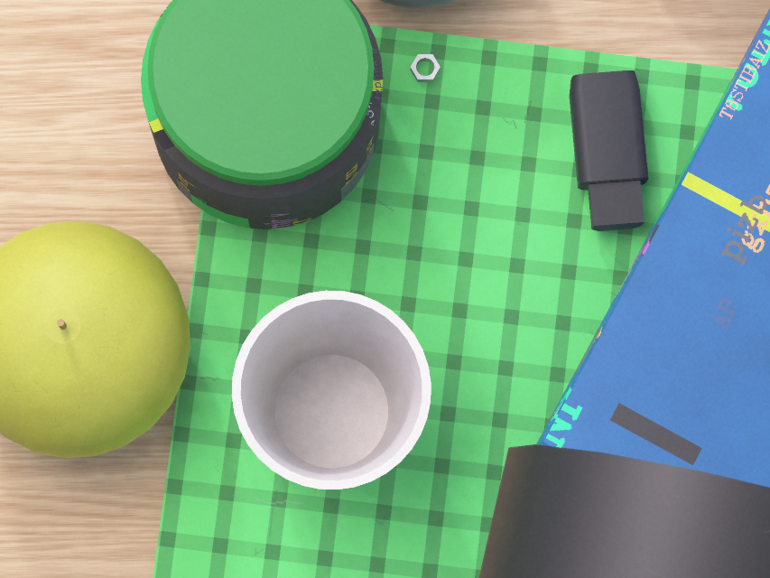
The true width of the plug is 0.026 meters.
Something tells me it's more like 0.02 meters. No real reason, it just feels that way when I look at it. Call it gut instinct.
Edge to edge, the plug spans 0.026 meters.
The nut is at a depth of 1.134 meters.
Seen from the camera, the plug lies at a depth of 1.117 meters.
